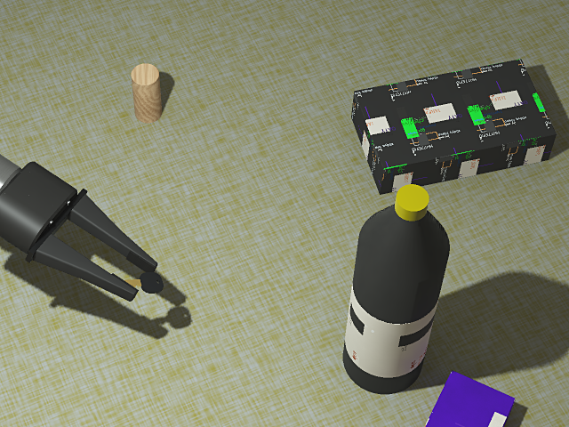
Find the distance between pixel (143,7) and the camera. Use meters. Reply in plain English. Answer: The depth is 1.8 m.
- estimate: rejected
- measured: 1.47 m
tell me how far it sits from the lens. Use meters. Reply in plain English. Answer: That's 1.47 m.
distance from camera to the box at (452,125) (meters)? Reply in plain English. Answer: It's 1.34 m away.
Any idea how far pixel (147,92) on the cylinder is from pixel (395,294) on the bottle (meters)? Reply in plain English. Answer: I get 0.39 m.
